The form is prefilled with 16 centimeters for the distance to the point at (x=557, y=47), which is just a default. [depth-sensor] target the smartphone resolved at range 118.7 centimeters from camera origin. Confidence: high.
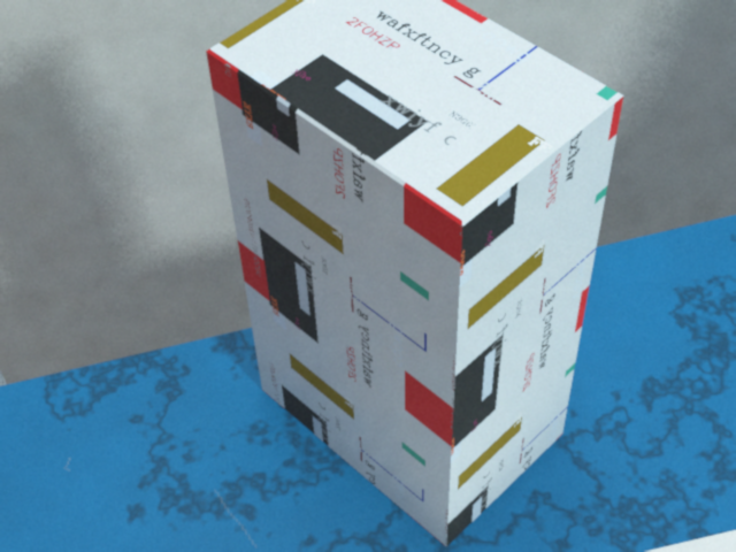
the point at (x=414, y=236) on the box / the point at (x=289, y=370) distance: 13.1 centimeters
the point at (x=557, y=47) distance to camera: 77 centimeters
